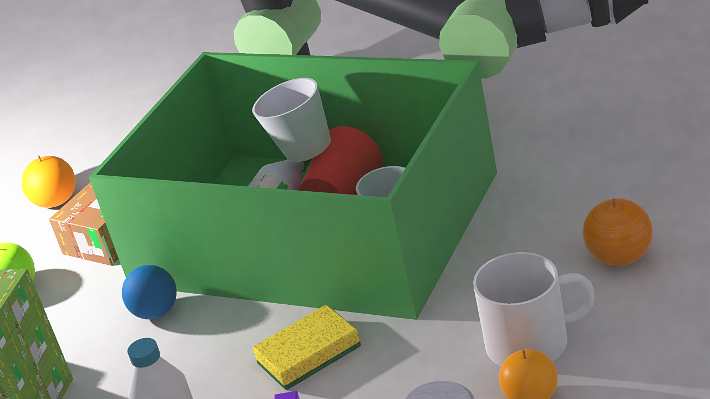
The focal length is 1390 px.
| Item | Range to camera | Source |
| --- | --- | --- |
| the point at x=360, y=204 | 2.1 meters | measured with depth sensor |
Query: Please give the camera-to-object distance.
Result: 2.1 meters.
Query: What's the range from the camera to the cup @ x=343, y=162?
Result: 2.42 meters.
